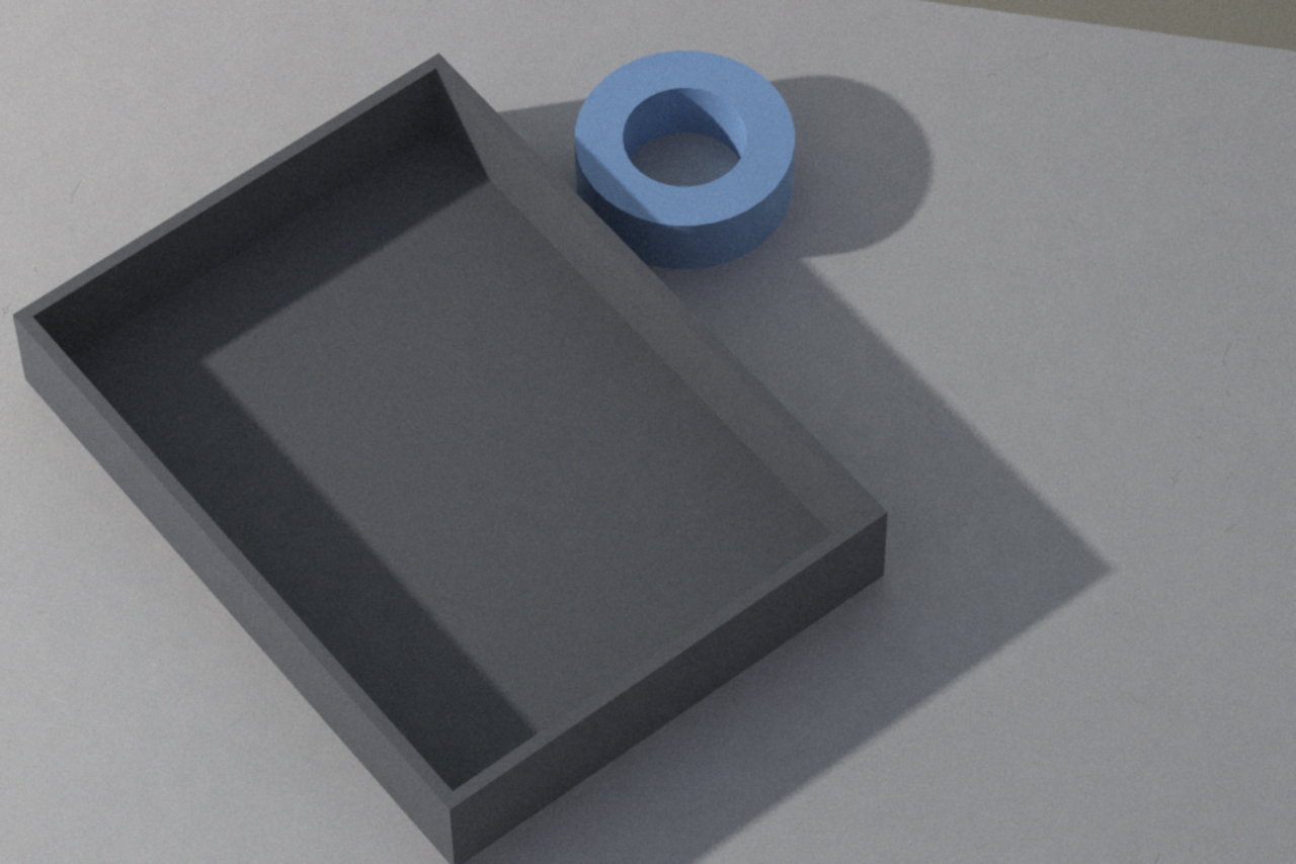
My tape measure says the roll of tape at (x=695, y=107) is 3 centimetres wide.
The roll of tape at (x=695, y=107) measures 3 centimetres across.
